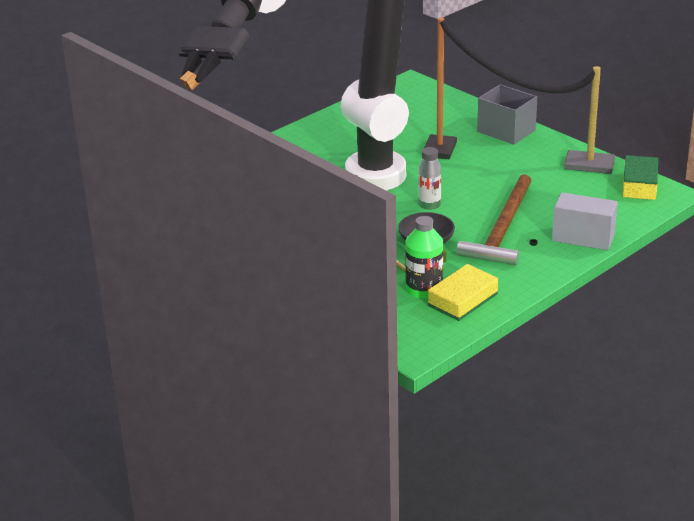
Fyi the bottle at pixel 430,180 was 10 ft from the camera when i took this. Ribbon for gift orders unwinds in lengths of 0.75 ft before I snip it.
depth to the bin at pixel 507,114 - 11 ft
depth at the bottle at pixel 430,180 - 10 ft
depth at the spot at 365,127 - 10 ft
